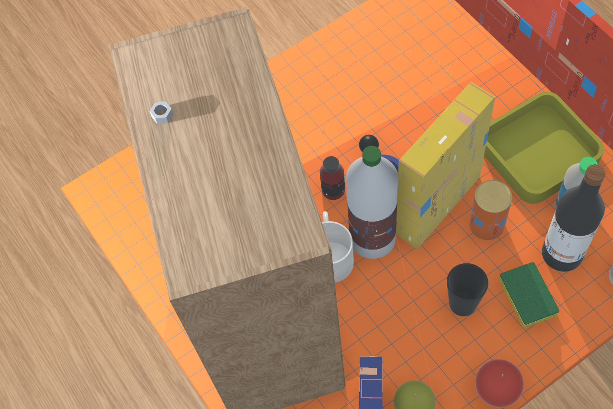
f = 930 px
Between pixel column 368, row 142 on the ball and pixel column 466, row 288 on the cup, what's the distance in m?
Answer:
0.35 m
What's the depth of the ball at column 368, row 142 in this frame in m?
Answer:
1.83 m
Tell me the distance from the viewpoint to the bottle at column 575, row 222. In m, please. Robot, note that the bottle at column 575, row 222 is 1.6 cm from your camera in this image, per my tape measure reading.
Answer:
1.6 cm can't be right. It looks like about 1.56 m.
